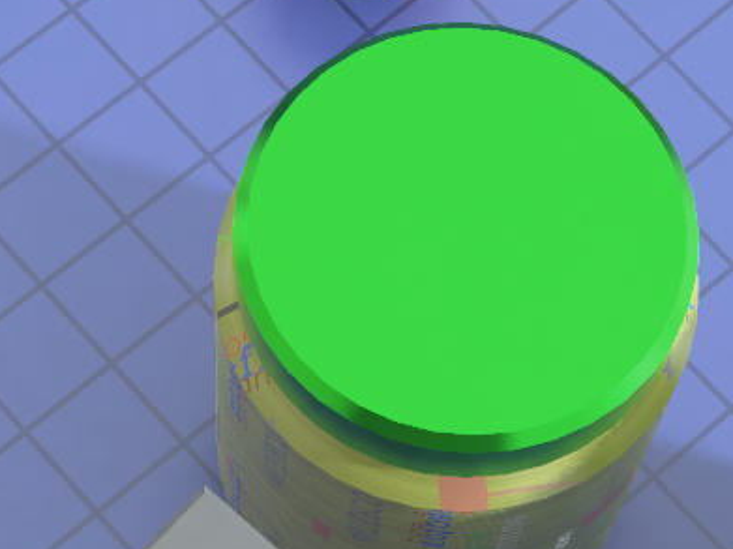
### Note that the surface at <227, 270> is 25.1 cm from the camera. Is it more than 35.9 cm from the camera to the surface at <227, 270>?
No.

